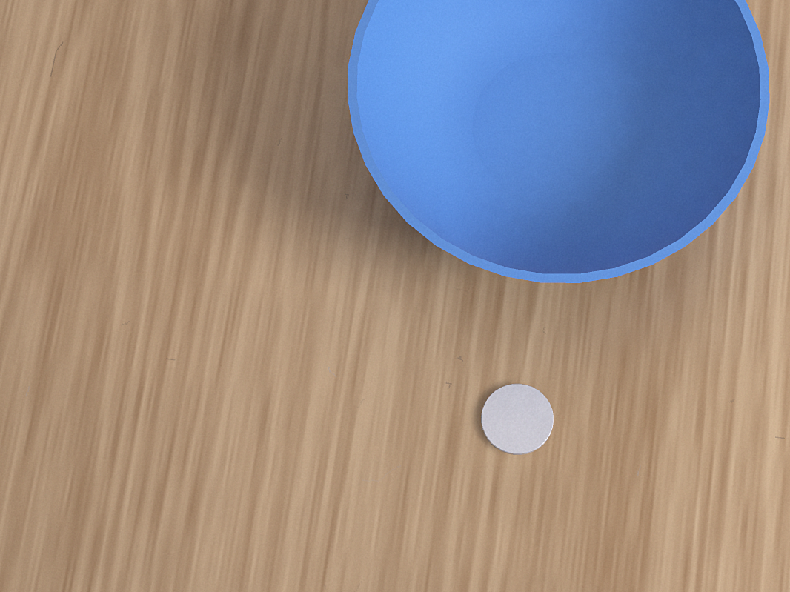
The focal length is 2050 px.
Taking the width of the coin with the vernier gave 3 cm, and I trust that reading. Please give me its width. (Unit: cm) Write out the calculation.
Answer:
Physical size ≈ 3.0 cm (your figure)
Answer: 3.0 cm
